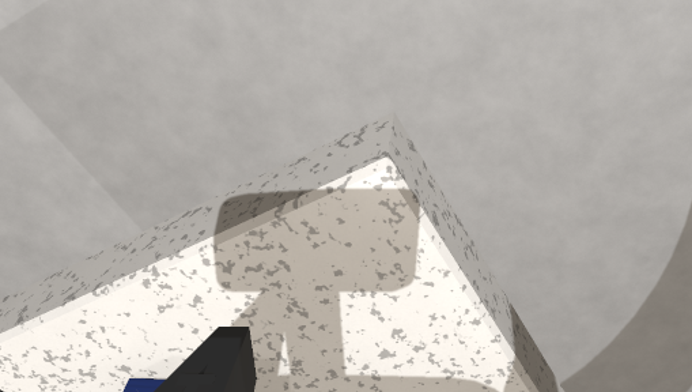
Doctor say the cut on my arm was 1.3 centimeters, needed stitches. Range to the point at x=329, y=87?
Around 111.5 centimeters

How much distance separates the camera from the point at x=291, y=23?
Around 106.6 centimeters

